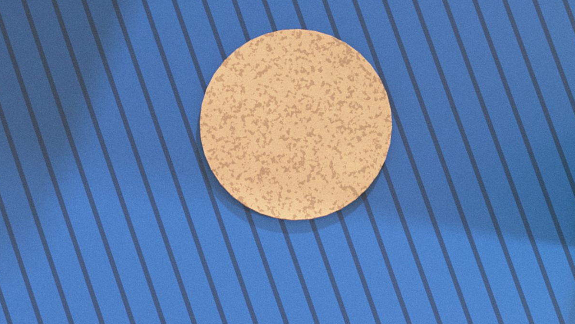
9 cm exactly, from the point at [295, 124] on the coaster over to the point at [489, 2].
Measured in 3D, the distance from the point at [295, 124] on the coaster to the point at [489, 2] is 9 cm.
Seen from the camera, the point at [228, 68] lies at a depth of 67 cm.
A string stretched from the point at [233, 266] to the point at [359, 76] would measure 9 cm.
